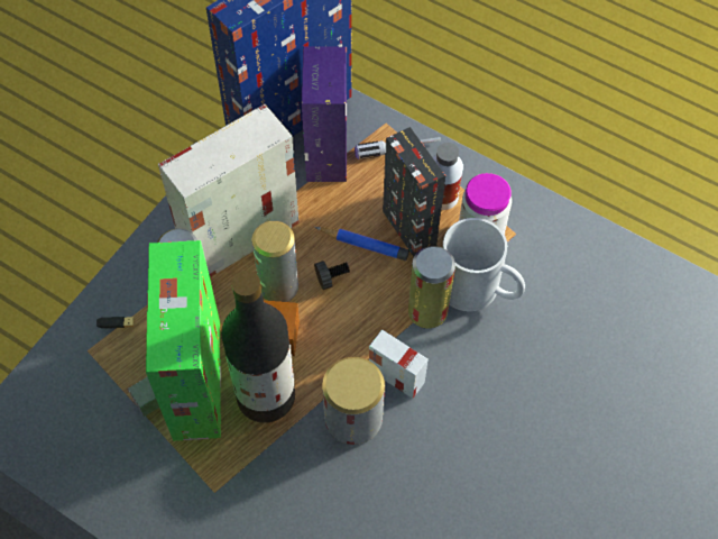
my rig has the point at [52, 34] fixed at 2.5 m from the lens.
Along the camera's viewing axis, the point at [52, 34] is 2.5 m out.
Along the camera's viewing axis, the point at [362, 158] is 1.6 m out.
